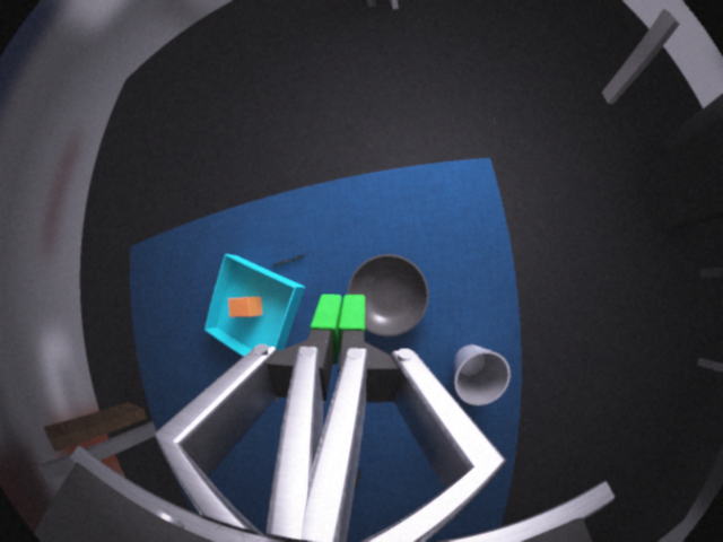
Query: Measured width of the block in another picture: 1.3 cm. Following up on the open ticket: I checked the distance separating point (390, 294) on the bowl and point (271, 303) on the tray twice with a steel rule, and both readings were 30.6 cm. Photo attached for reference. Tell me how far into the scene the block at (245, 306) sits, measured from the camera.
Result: 59.7 cm.
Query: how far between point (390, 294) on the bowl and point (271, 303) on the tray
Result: 30.6 cm.
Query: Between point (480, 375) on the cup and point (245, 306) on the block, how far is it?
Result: 57.9 cm.
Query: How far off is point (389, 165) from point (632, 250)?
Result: 235.6 cm.
